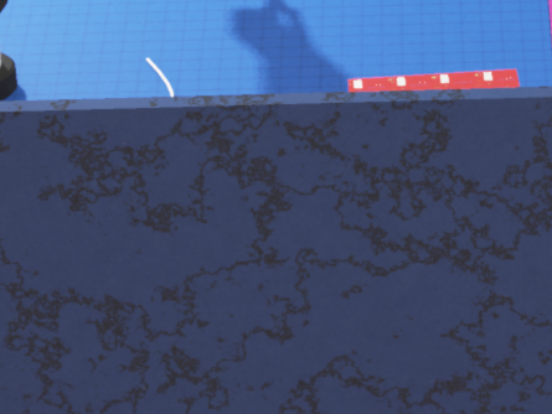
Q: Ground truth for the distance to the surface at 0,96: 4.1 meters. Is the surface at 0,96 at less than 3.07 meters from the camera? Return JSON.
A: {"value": false}
